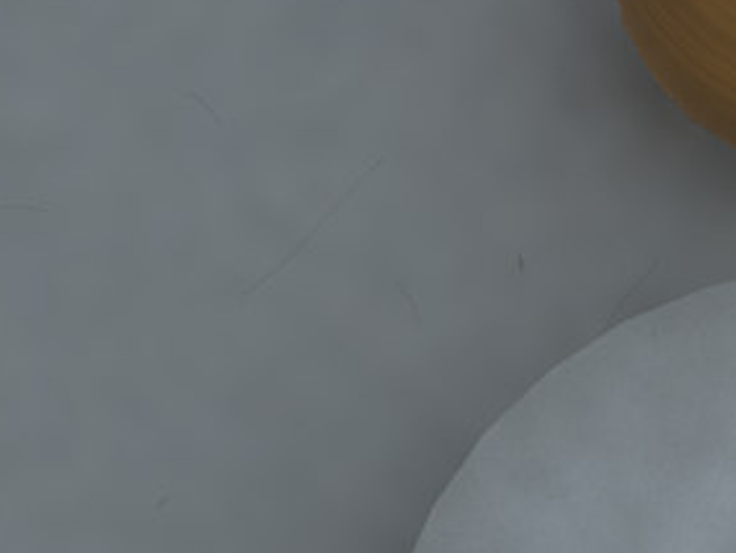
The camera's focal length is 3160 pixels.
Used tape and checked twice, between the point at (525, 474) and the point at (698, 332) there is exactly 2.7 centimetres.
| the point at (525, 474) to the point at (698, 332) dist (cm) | 2.7 |
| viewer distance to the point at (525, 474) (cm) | 33.7 |
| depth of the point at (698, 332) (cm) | 34.8 |
